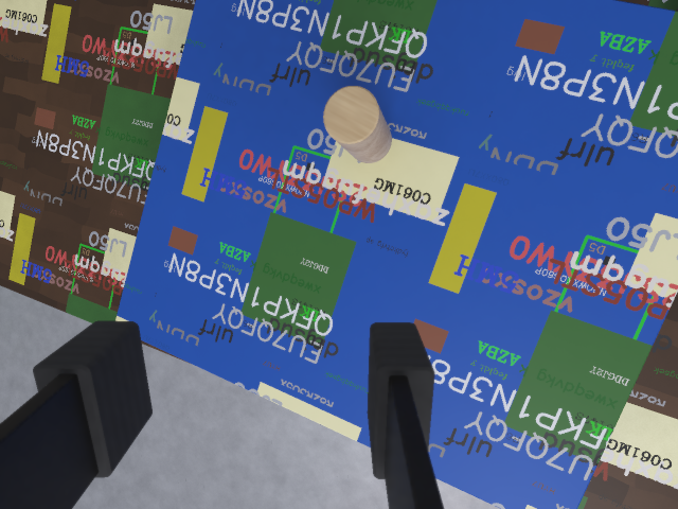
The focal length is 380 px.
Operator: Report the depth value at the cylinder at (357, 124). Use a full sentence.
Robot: The cylinder at (357, 124) has a depth from the camera of 5.6 in.
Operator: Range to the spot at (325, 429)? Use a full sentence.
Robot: In camera coordinates, the spot at (325, 429) has a depth of 43 in.
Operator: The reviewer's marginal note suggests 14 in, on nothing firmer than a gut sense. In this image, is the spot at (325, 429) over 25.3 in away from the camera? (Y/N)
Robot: Y.
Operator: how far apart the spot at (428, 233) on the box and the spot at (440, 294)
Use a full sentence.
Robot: Measured in 3D, the distance from the spot at (428, 233) on the box to the spot at (440, 294) is 1.1 in.
